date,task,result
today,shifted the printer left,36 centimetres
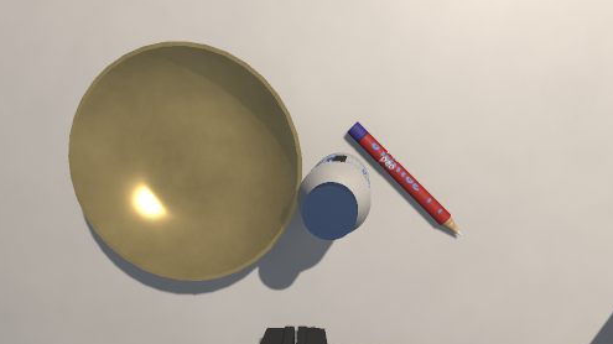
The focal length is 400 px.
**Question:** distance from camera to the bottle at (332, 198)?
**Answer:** 21 centimetres or so.

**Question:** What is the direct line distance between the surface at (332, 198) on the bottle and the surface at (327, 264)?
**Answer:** It comes to 13.8 centimetres.

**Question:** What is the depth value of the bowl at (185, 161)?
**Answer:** The bowl at (185, 161) sits about 33.3 centimetres away.

